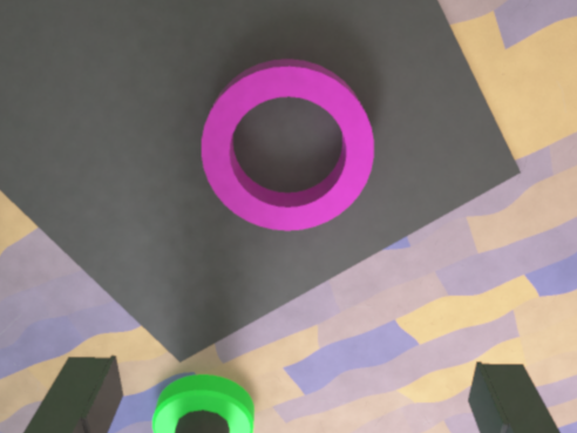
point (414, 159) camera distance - 36.2 cm.
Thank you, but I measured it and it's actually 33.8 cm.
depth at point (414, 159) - 33.8 cm.
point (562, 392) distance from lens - 43.9 cm.
